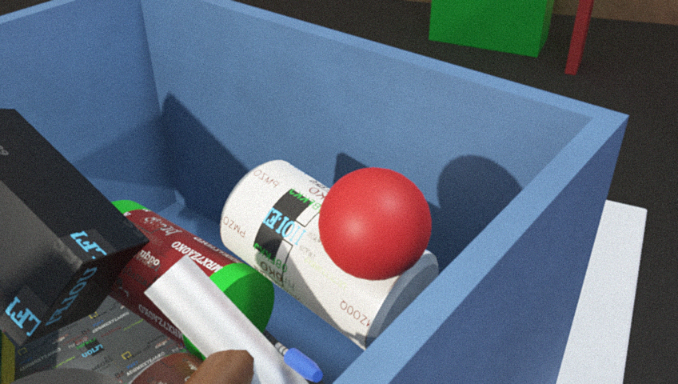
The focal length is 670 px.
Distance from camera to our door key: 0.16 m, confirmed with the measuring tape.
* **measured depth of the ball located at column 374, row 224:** 0.308 m
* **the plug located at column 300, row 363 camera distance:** 0.308 m
